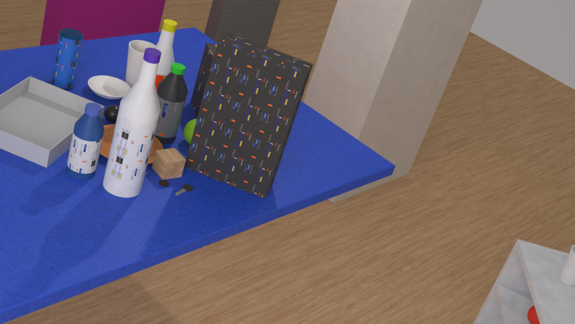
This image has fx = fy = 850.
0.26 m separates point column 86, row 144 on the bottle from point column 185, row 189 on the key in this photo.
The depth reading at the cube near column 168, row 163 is 1.97 m.
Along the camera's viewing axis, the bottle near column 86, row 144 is 1.85 m out.
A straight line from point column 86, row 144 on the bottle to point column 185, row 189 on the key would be 0.26 m long.
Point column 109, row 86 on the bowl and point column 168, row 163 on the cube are 0.43 m apart.
